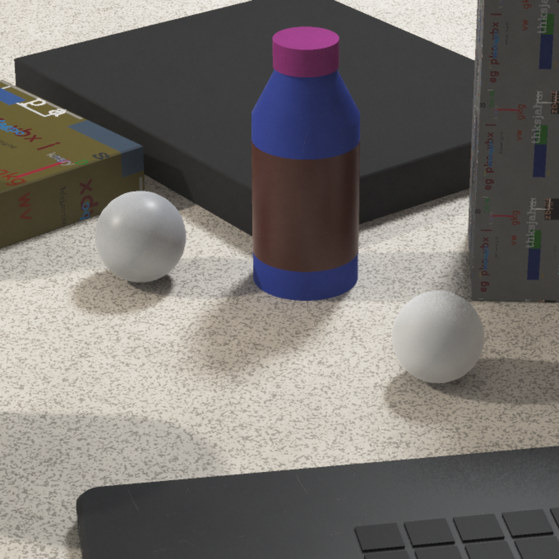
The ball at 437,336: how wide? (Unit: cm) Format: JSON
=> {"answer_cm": 3.9}
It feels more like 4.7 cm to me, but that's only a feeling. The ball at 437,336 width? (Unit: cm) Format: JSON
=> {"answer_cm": 3.9}
